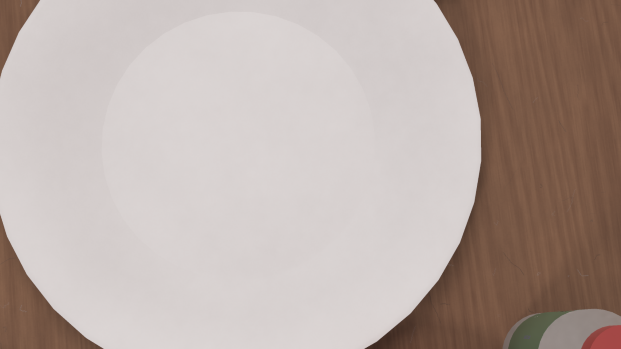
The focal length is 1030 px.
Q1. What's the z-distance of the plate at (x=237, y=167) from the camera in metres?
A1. The camera sees the plate at (x=237, y=167) at a depth of 0.55 meters.

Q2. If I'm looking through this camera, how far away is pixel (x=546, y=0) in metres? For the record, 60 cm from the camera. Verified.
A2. The camera depth at pixel (x=546, y=0) is 0.6 meters.

